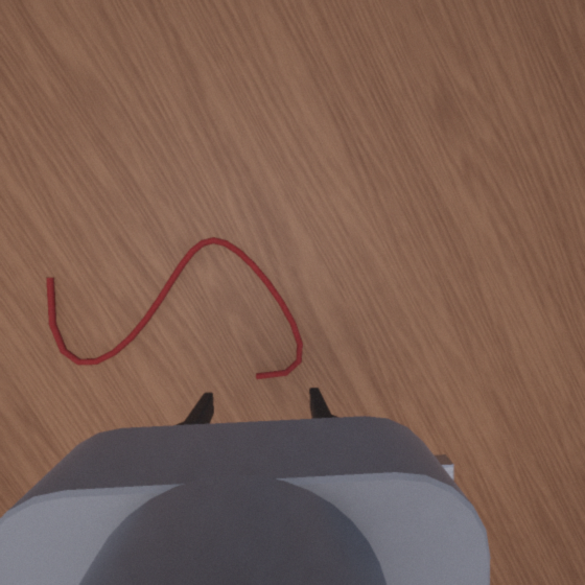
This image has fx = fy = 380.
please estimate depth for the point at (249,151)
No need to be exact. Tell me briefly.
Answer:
That's 0.22 m.
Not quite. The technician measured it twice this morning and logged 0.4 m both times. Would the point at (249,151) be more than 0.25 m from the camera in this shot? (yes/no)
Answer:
Yes.
